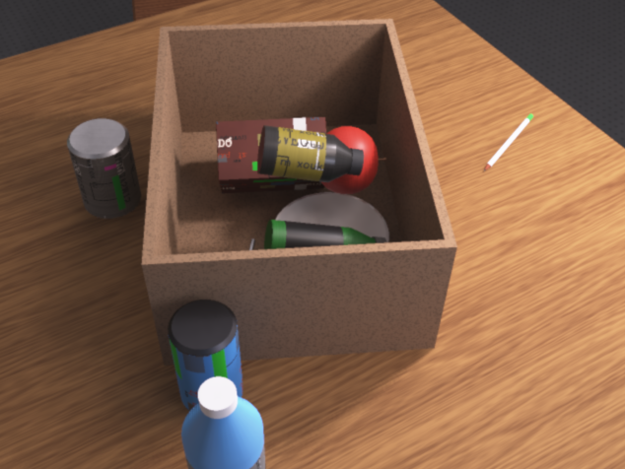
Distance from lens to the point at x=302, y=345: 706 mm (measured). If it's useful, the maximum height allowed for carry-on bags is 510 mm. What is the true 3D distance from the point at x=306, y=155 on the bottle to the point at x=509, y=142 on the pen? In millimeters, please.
323 mm
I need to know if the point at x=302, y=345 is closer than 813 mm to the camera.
yes
